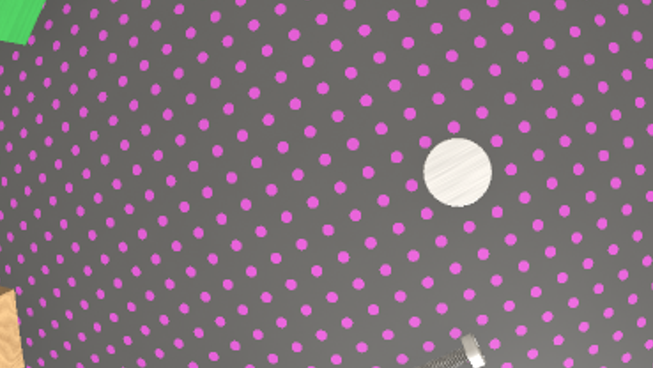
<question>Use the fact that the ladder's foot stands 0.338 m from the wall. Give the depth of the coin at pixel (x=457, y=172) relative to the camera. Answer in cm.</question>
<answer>I'd estimate 15.3 cm.</answer>
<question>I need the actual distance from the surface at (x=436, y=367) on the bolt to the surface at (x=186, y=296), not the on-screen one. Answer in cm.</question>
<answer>Looks like 8.9 cm.</answer>
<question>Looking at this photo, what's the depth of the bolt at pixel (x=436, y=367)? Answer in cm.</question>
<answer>The depth is 15.3 cm.</answer>
